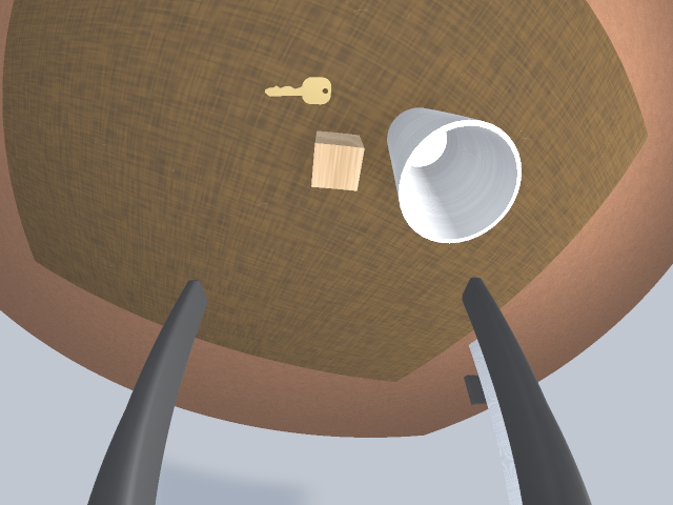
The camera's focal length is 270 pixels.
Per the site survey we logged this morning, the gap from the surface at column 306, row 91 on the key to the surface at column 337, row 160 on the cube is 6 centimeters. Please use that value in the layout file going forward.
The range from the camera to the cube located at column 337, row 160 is 18 centimeters.
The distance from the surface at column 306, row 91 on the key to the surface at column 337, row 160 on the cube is 6 centimeters.
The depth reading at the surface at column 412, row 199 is 17 centimeters.
